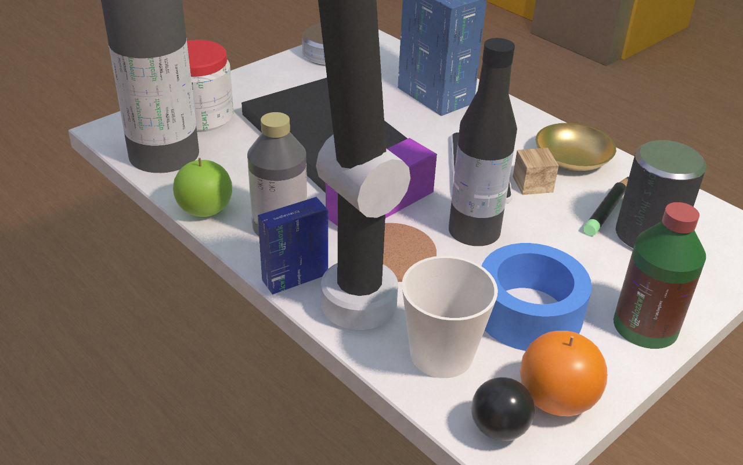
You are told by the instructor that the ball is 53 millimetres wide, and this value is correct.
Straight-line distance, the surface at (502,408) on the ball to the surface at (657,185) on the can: 331 millimetres.
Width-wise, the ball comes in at 53 millimetres.
